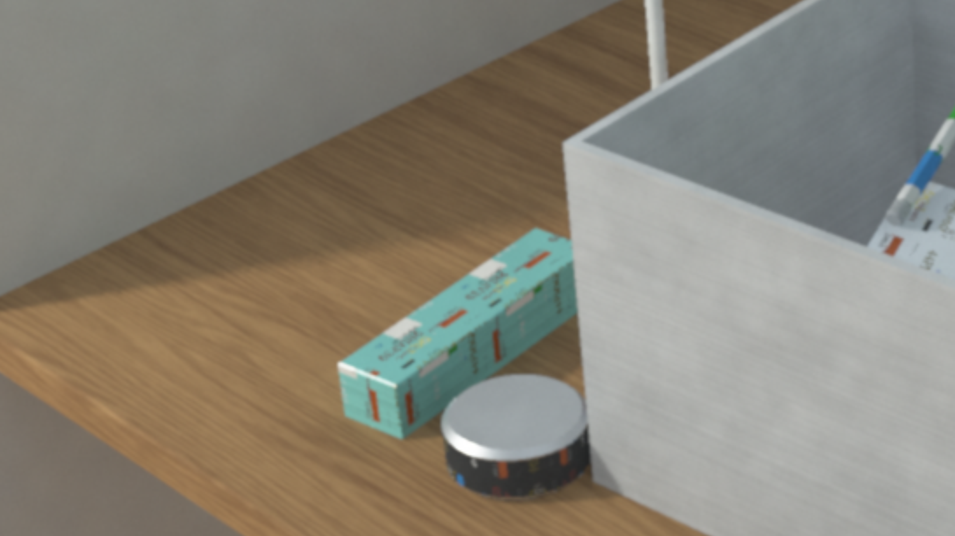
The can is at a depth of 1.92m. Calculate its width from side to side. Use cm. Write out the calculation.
Depth ~ 192.0 cm (given)
Endpoints: (443, 444), (588, 431)
Apparent size = sqrt((588 - 443)**2 + (444 - 431)**2) = 146 px
Focal length ~ 3050 px
Actual size = depth * apparent size / focal length = 192.0 * 146 / 3050 = 9.2 cm
